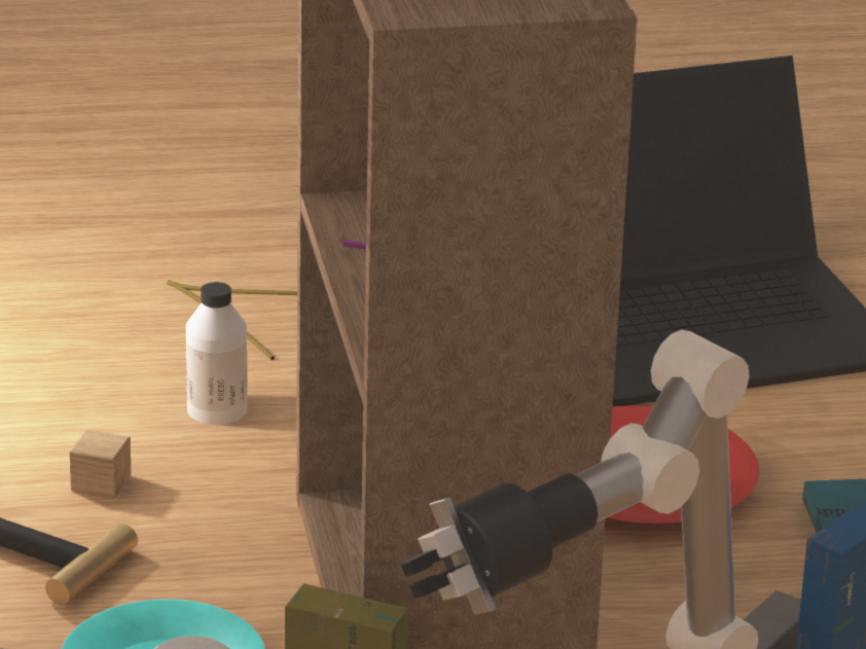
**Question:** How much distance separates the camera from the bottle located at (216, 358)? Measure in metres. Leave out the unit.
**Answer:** 3.05

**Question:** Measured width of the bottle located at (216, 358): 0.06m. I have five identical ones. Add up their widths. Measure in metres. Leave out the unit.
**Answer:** 0.3

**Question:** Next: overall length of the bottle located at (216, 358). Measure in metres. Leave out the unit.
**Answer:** 0.15

